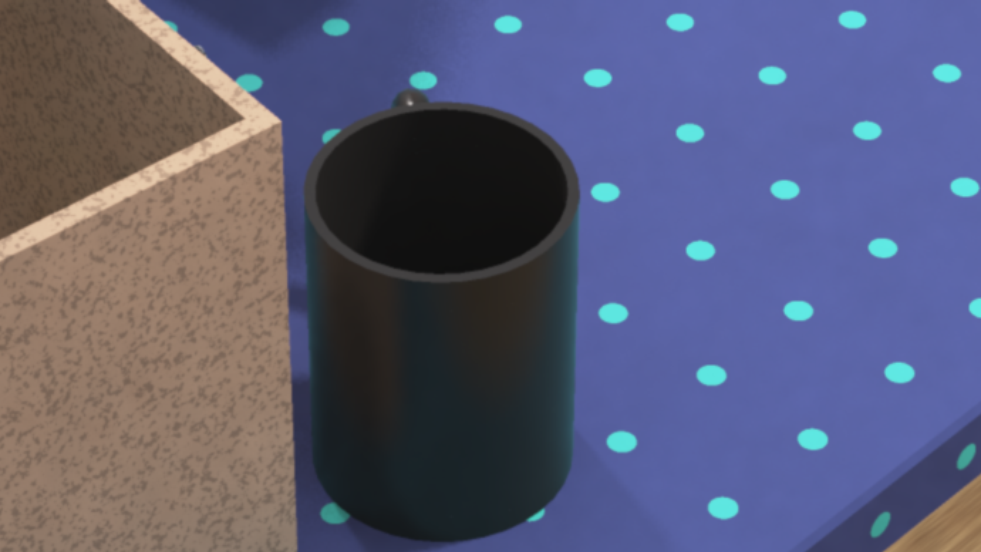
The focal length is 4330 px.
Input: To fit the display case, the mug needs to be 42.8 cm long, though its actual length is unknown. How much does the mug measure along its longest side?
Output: Approximately 11.5 cm.
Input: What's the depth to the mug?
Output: The depth is 109.7 cm.
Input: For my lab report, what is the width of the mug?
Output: I'd say 6.9 cm.
